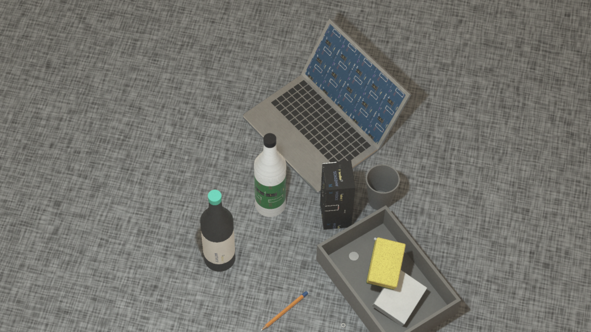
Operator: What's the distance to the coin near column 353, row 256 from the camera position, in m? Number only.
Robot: 3.15
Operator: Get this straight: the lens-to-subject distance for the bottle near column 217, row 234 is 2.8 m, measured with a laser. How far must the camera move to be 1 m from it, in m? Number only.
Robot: 1.8
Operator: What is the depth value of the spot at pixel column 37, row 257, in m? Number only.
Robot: 2.96
